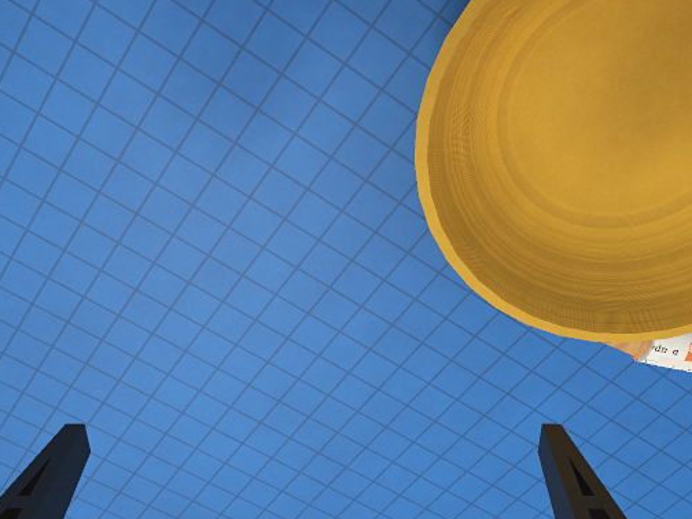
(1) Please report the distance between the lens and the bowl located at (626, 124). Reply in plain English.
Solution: Measured from the camera, the bowl located at (626, 124) is 20 centimetres away.
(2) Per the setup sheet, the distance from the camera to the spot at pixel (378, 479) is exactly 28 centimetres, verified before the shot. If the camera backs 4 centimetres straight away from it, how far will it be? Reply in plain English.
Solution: That would be 32 centimetres.
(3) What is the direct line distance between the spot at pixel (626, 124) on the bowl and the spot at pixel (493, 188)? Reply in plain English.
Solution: As the crow flies, the spot at pixel (626, 124) on the bowl to the spot at pixel (493, 188) is 4 centimetres.
